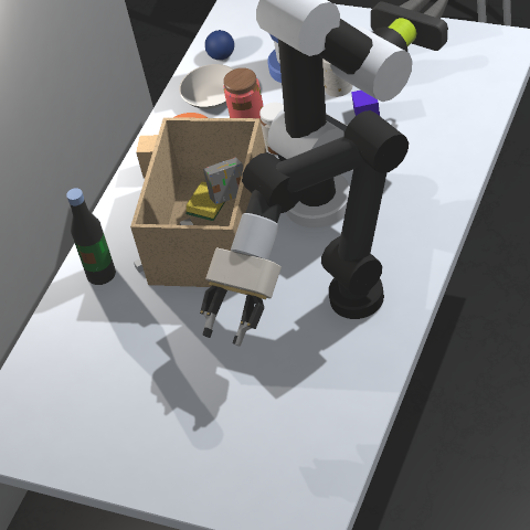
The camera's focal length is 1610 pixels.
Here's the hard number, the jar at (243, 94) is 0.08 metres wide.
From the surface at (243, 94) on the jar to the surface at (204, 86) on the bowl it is 0.25 metres.
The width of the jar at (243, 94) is 0.08 metres.
